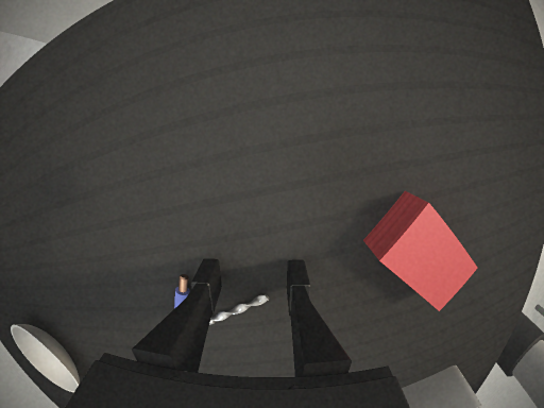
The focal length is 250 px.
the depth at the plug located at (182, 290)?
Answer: about 13.1cm
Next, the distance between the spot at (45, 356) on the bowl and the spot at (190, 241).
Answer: about 28.6cm
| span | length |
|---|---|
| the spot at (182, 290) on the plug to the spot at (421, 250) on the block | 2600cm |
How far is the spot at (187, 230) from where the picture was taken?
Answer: about 12.8cm
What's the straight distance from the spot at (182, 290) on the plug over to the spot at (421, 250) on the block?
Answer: I think there's been a mix-up: it looks like 13.2cm, not 2600cm.
